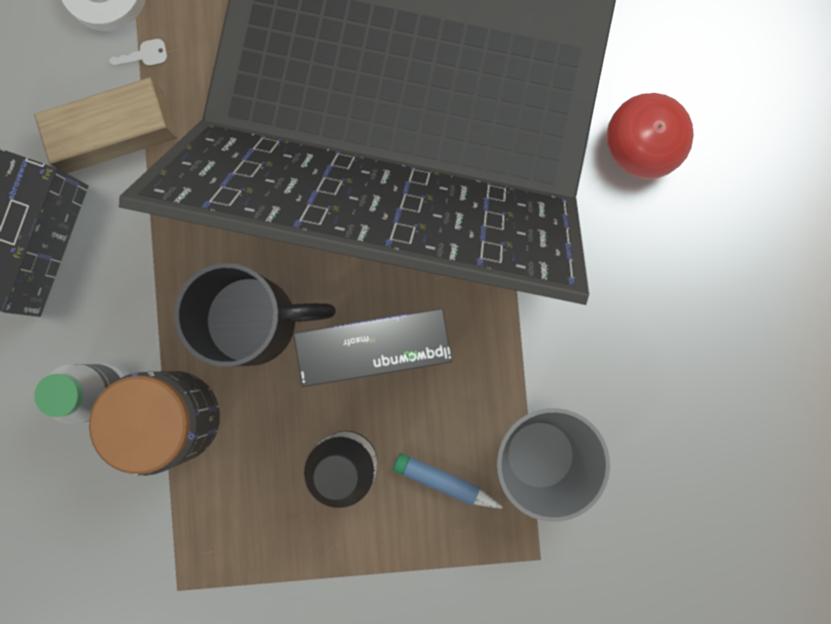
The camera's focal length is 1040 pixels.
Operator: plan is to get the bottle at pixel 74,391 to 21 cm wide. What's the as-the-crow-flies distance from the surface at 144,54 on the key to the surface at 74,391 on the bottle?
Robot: Roughly 28.7 cm
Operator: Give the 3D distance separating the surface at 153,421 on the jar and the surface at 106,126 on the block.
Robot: Roughly 23.9 cm
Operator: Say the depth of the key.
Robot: Roughly 83.6 cm
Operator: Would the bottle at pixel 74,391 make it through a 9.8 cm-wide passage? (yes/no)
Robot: Yes
